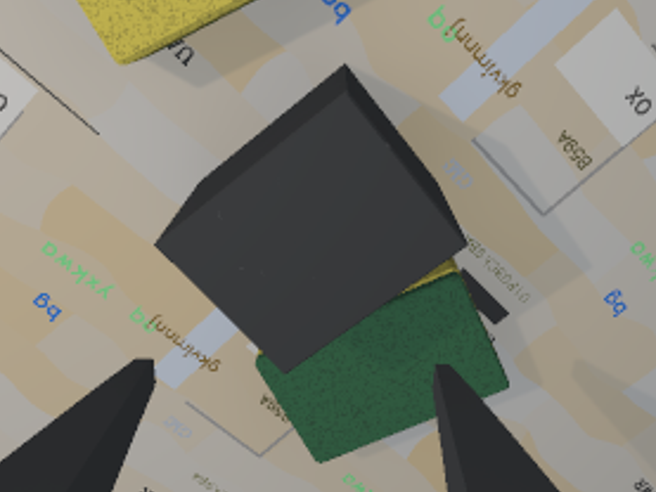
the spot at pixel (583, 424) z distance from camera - 0.3 m.
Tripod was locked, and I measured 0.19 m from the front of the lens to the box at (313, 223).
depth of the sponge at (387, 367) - 0.26 m.
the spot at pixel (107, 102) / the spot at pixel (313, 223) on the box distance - 0.11 m.
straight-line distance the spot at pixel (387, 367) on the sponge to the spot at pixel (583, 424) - 0.12 m.
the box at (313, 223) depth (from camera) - 0.19 m.
